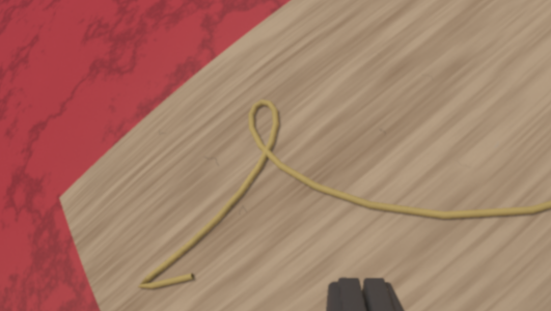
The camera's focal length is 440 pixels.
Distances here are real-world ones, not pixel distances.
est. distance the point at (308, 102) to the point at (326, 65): 24 millimetres
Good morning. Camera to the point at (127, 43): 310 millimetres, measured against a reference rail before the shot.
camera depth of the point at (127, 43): 310 millimetres
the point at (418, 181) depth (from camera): 189 millimetres
